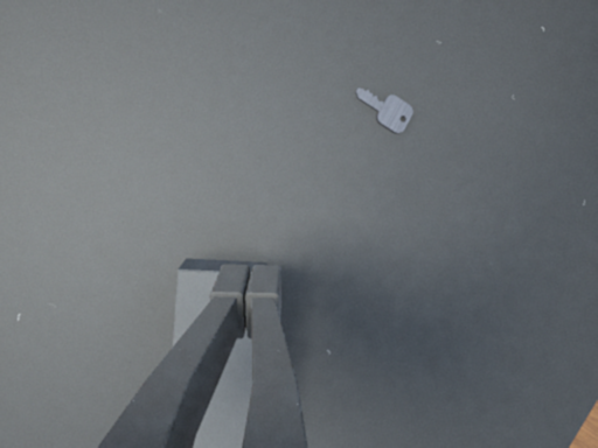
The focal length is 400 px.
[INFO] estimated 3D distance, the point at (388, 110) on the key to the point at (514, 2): 11.3 cm
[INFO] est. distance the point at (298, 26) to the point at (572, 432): 32.7 cm
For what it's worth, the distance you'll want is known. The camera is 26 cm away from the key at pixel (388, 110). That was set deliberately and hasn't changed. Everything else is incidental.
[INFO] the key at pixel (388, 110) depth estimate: 26 cm
